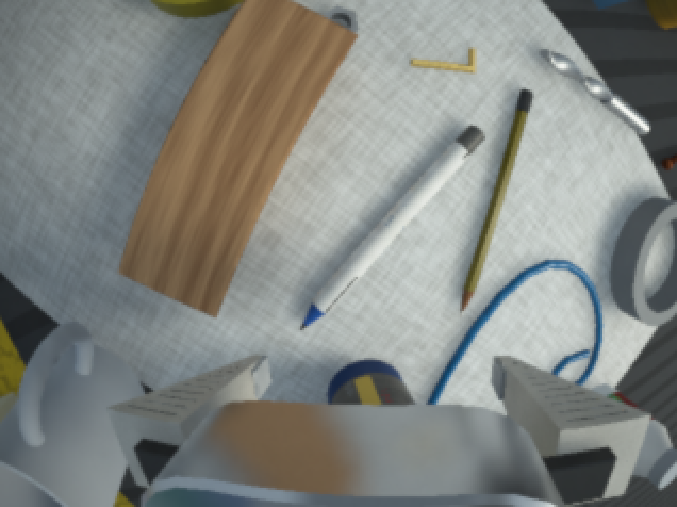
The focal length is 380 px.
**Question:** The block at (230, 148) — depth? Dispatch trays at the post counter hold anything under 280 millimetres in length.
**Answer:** 137 millimetres

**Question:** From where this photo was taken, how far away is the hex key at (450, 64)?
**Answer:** 167 millimetres

